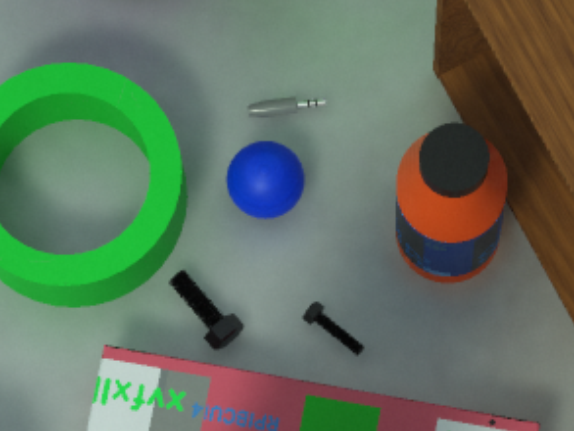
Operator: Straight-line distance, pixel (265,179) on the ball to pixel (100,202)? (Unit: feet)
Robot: 0.3 feet
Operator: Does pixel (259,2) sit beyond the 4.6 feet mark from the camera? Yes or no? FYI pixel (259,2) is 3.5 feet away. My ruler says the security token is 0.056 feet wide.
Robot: no
